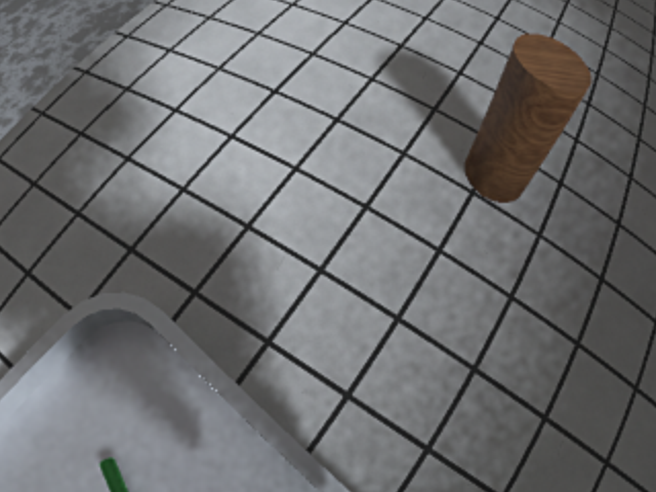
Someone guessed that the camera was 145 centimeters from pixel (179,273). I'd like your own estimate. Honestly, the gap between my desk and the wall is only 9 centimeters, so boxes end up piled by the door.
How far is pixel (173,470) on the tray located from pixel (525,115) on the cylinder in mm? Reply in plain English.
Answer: It's about 203 mm.
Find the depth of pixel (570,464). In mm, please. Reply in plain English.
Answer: 182 mm.
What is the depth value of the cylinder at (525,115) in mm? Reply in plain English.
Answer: 187 mm or so.
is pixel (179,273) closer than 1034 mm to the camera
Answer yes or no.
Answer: yes
